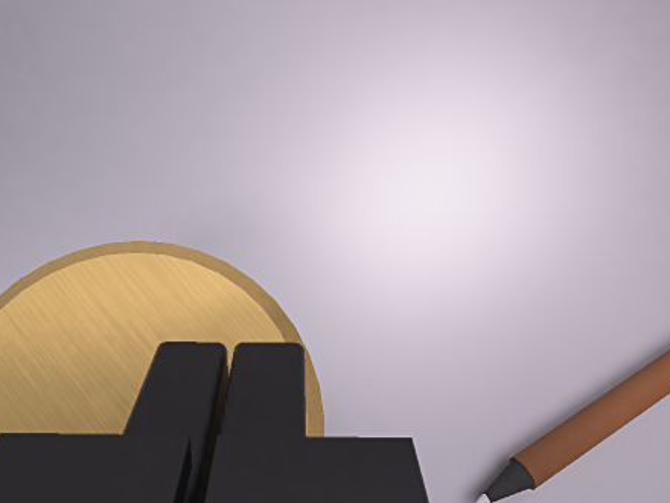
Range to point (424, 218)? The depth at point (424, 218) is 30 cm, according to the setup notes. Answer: 30 cm
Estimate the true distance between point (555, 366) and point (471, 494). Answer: 6.8 cm
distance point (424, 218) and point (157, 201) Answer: 12.5 cm
